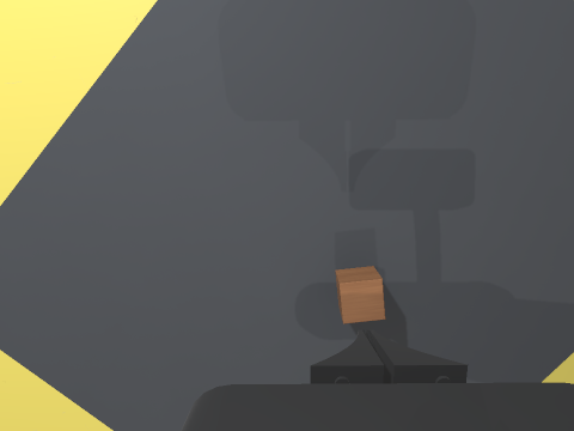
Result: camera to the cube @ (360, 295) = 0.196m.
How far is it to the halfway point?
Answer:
0.098m
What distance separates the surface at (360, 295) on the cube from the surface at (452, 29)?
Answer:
approx. 0.175m
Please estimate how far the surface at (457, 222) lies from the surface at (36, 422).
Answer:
approx. 0.336m
